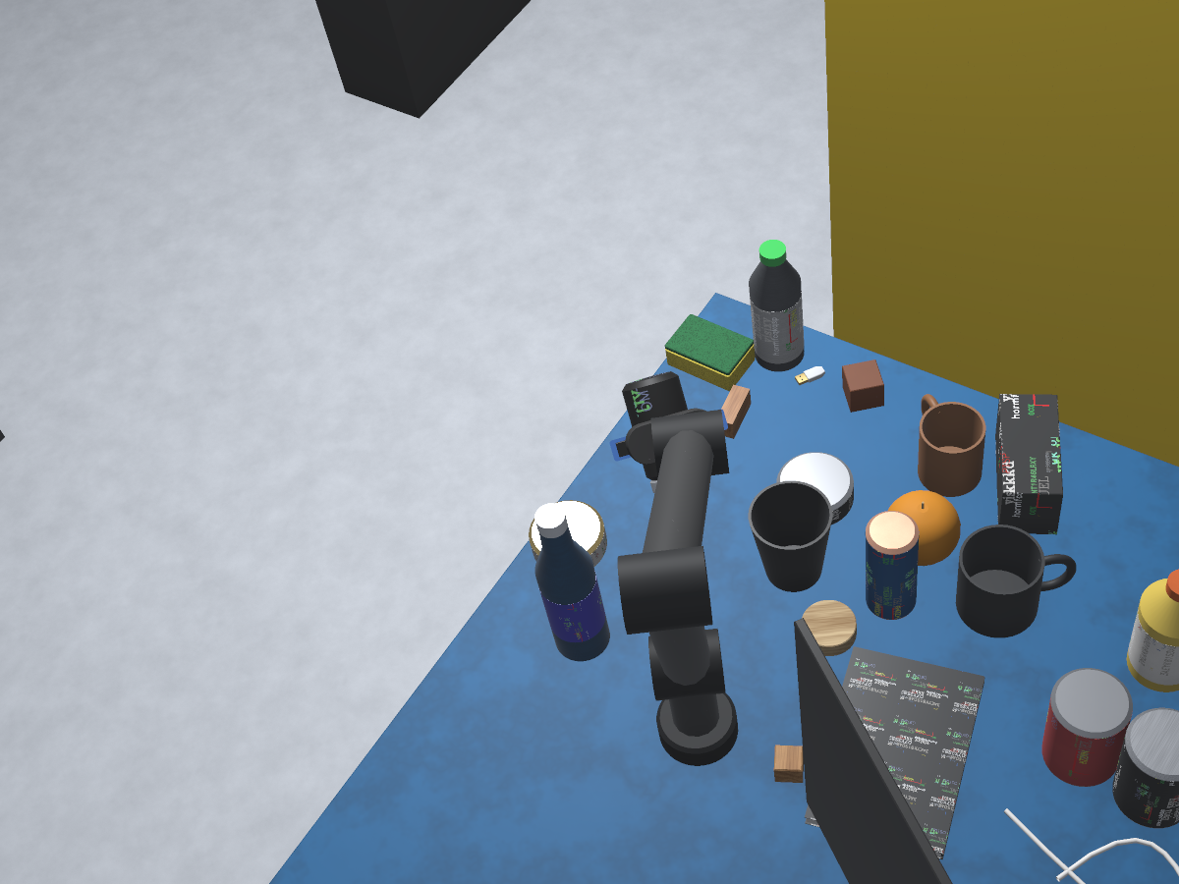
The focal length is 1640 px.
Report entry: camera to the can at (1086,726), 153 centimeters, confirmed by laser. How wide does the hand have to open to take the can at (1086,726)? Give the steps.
Distance = 153.0 cm (as stated)
Opposite edges: (1047, 716), (1123, 737)
Span in pixels = √((1123 − 1047)² + (737 − 716)²) = 79 px
Actual span = distance × span in pixels / focal length = 153.0 × 79 / 1640 = 7.4 cm
